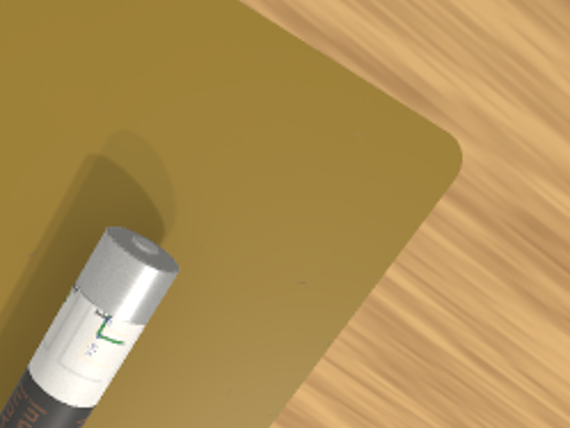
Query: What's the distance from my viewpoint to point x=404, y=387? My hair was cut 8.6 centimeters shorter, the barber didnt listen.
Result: About 23.2 centimeters
